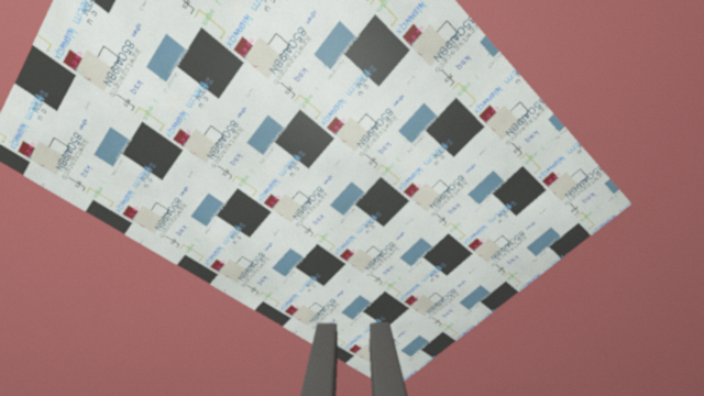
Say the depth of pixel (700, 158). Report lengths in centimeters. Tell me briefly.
Roughly 19.2 centimetres from the viewpoint.

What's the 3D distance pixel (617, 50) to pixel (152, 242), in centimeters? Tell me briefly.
Just about 27.3 centimetres.

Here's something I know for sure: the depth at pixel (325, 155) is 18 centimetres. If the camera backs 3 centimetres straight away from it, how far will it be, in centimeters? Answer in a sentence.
Going by the figure you gave, it's 21 centimetres.

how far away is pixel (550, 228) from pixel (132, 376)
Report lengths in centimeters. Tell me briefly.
30.3 centimetres

